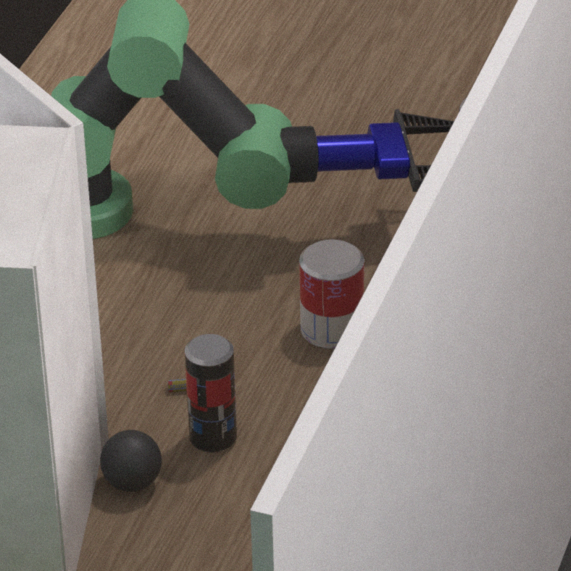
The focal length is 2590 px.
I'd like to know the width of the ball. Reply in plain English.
7 cm or so.

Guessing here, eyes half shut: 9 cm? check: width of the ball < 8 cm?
Yep.

